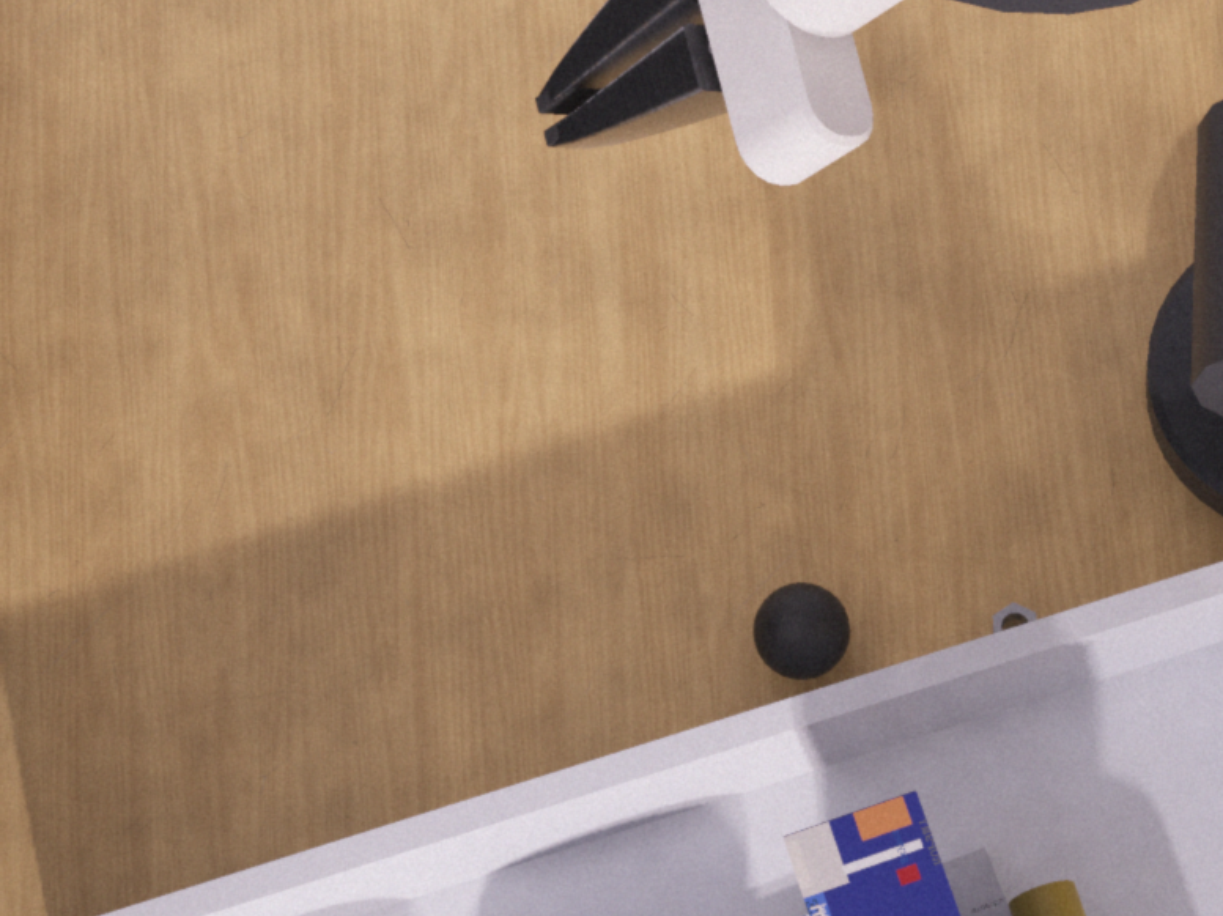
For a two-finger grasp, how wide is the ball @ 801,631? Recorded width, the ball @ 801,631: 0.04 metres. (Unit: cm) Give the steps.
Real size = 4.0 cm (your figure)
There's nothing to calculate: the width is 4.0 cm.
